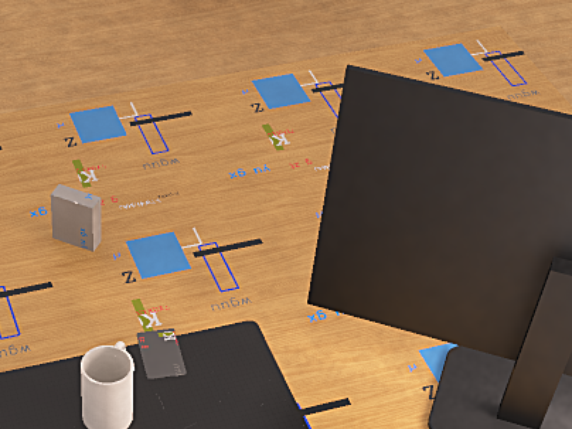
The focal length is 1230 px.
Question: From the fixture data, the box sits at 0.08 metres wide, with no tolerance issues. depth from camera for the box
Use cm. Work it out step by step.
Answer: Real size ≈ 8.0 cm (as stated)
Edge pixels: (52, 209), (101, 226)
Apparent size = √((101 − 52)² + (226 − 209)²) = 52 px
Distance = focal length × real size ÷ apparent size = 1230 × 8.0 ÷ 52 = 189.2 cm
